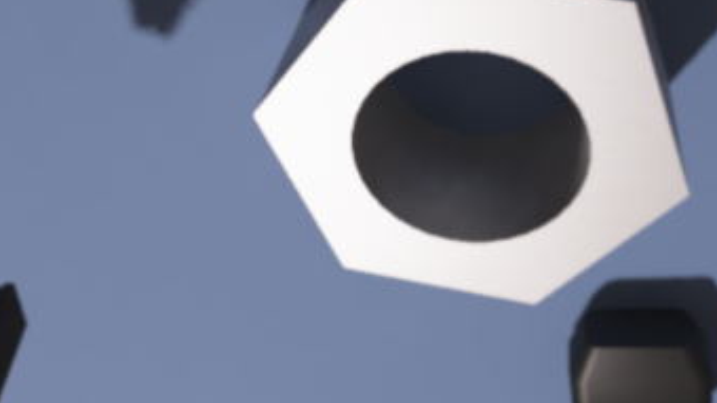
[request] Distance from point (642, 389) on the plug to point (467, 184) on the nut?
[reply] Close to 4.2 cm.
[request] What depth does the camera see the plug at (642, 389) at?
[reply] Depth: 12.1 cm.
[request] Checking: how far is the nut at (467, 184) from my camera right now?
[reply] Roughly 10.3 cm.
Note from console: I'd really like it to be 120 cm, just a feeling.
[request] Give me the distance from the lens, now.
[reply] About 10.3 cm.
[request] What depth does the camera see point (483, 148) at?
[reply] 10.8 cm, roughly.
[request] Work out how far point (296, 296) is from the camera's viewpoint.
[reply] Roughly 13.6 cm from the viewpoint.
